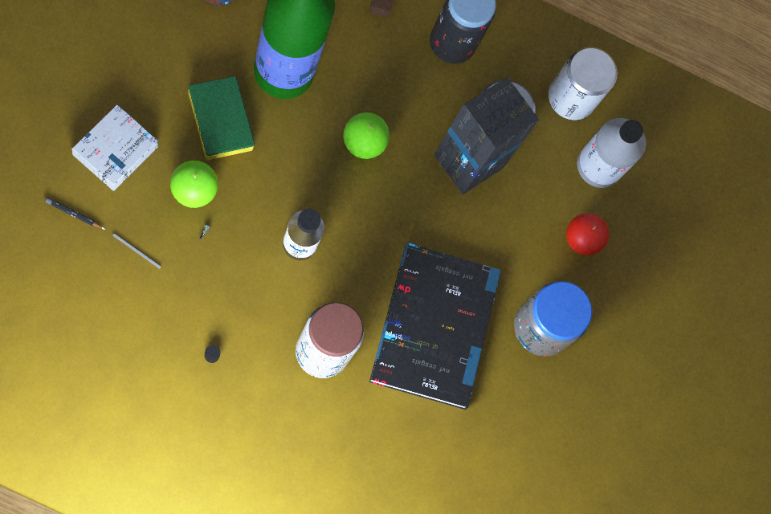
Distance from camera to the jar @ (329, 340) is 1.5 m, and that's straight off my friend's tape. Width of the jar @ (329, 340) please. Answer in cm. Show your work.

Distance from the camera ≈ 150.0 cm (your figure)
Endpoints: (306, 324), (353, 355)
Span in the image = √((353 - 306)² + (355 - 324)²) = 56 px
Focal length ≈ 1550 px
True span = distance from the camera × span in the image / focal length = 150.0 × 56 / 1550 = 5.4 cm
